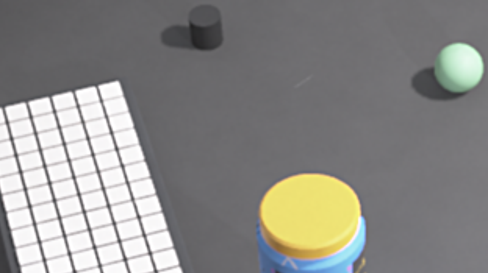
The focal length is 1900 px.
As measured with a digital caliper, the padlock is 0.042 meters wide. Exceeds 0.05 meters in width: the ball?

No.

